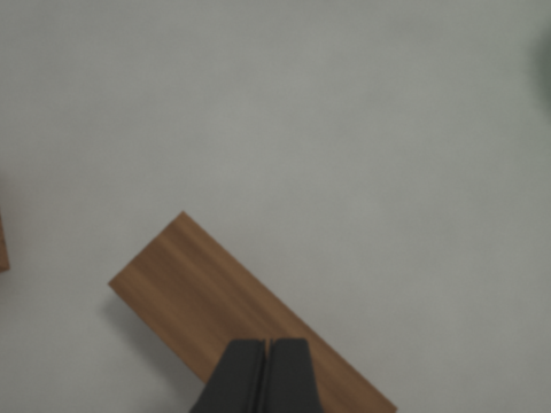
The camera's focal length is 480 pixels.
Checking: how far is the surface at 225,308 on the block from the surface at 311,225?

6.6 centimeters

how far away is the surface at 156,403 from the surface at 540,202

19.7 centimeters

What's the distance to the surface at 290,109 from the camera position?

24.7 centimeters

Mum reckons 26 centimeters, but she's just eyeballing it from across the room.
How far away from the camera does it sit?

24.7 centimeters

